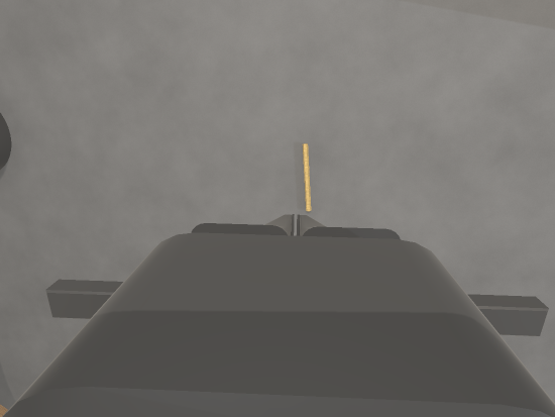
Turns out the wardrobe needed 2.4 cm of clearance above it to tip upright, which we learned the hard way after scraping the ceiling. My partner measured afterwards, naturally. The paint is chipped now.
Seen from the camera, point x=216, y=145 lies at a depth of 33.8 cm.
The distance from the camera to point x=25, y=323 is 44.5 cm.
